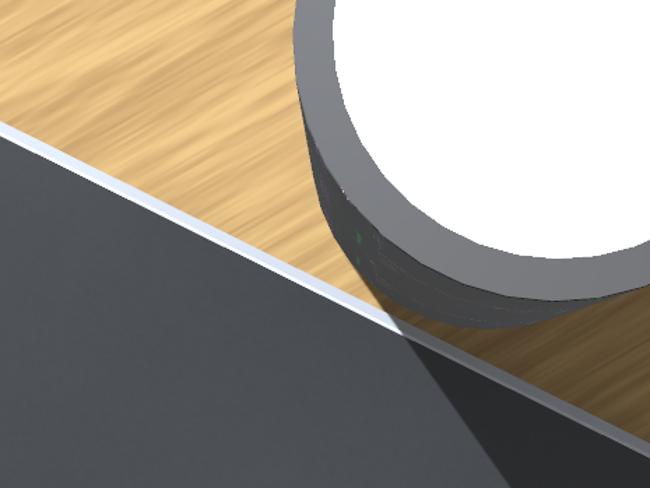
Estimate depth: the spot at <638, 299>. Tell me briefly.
390 mm from the camera.
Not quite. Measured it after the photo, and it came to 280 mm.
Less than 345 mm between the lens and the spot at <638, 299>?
yes
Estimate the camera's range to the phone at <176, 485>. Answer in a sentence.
The camera is 273 mm from the phone at <176, 485>.
